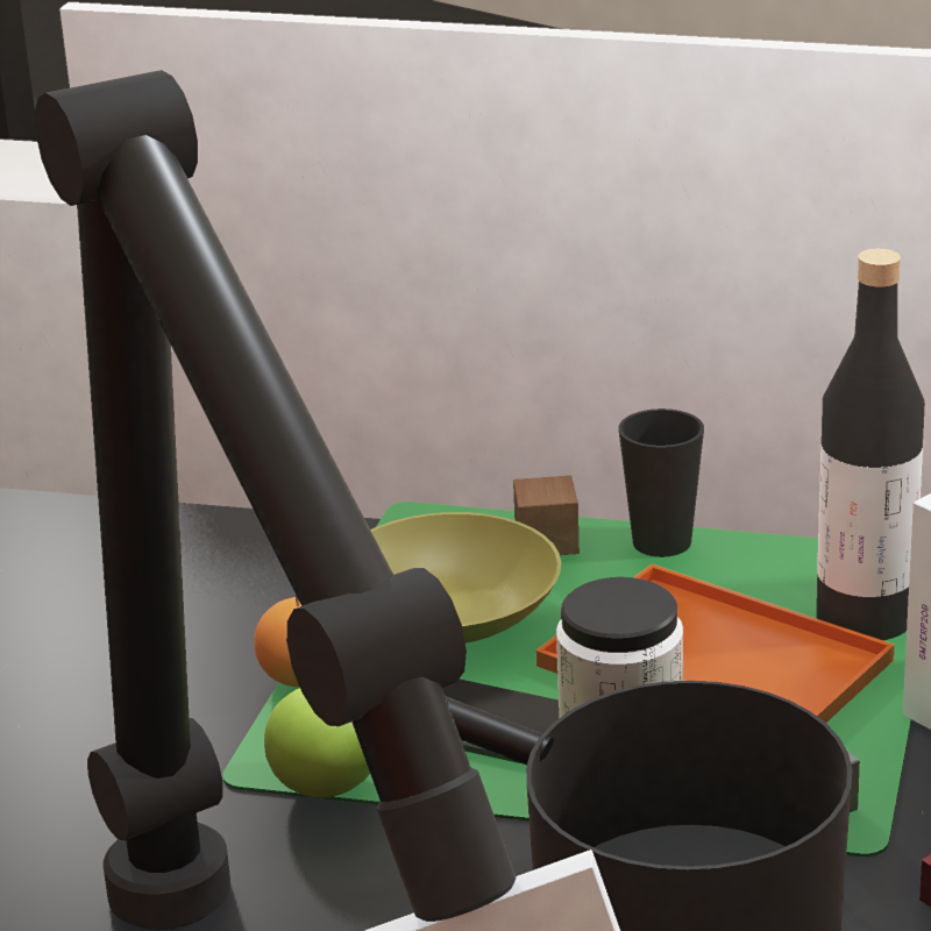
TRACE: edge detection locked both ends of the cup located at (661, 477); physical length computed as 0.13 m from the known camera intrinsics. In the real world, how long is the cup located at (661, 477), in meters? 0.13 m
